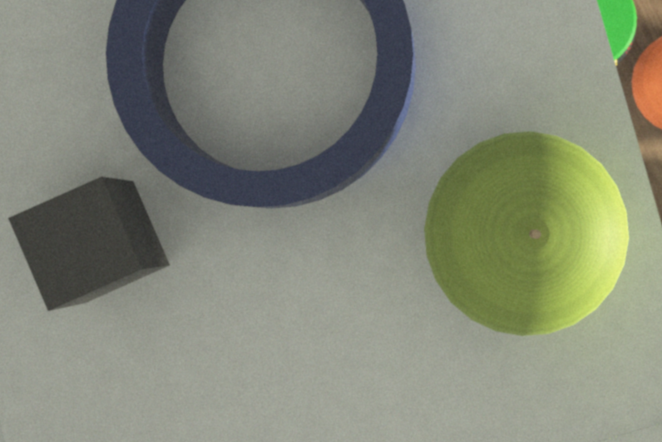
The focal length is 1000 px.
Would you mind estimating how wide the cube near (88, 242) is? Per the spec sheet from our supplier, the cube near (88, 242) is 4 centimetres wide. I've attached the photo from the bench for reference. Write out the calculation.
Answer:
Actual size ≈ 4.0 cm (as stated)
There's nothing to calculate: the width is 4.0 cm.
